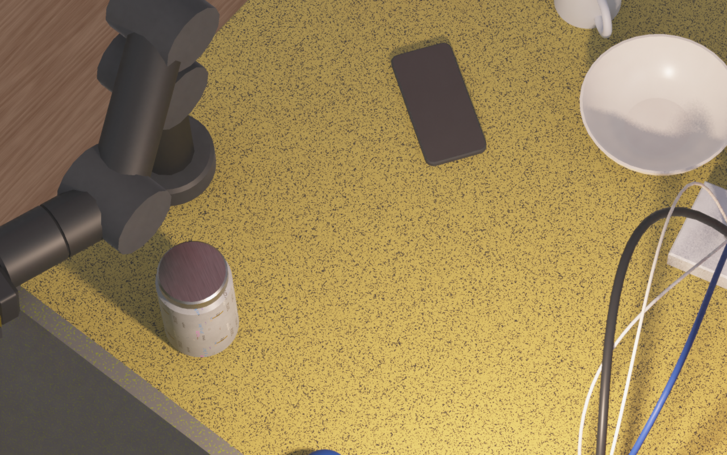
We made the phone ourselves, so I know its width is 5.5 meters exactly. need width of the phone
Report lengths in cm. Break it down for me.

5.5 meters can't be right, so I'll go by the picture.
Distance from the camera ≈ 316.3 cm
Opposite edges: (409, 114), (468, 93)
Apparent size = √((468 - 409)² + (114 - 93)²) = 63 px
Focal length ≈ 2860 px
Real size = distance from the camera × apparent size / focal length = 316.3 × 63 / 2860 = 7.0 cm
